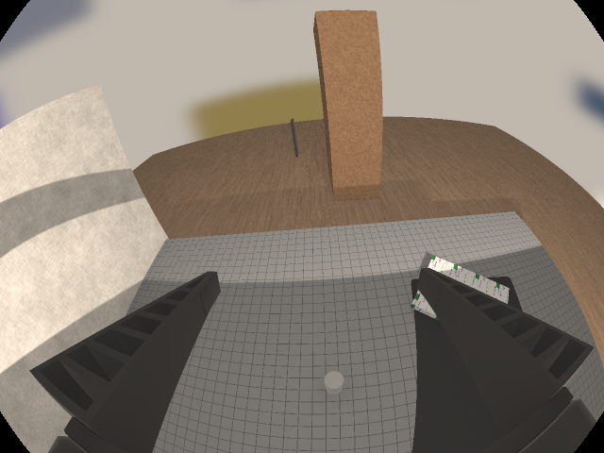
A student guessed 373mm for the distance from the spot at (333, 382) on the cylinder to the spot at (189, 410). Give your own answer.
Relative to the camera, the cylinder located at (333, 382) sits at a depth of 227mm.
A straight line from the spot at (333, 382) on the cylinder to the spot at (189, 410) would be 263mm long.
